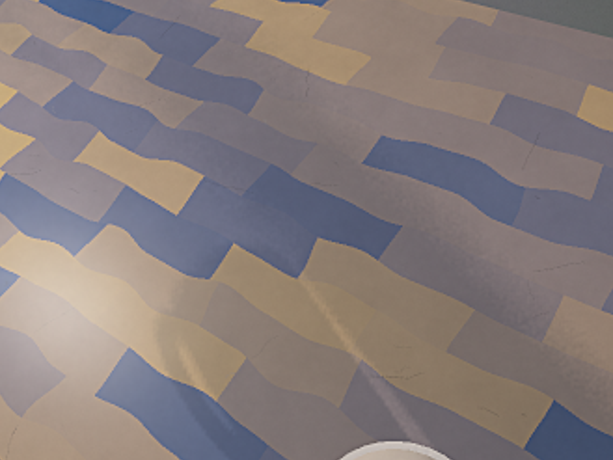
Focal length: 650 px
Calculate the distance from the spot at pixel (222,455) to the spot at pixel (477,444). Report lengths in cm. roughly 13.4 cm
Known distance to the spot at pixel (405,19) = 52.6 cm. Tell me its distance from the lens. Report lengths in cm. 52.6 cm
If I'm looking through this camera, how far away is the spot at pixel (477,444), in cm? roughly 34.1 cm
